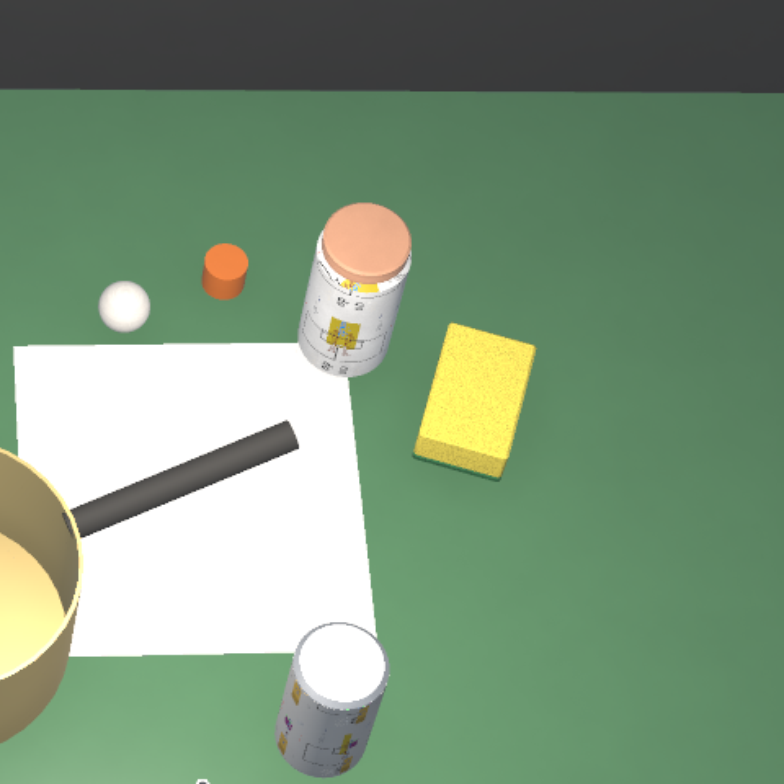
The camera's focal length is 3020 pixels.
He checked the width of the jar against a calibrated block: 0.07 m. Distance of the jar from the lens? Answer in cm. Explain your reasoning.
Physical size = 7.0 cm (given)
Edge pixels: (311, 277), (399, 301)
Size in the image = √((399 - 311)² + (301 - 277)²) = 91 px
Depth = focal length · physical size / size in the image = 3020 · 7.0 / 91 = 232.3 cm
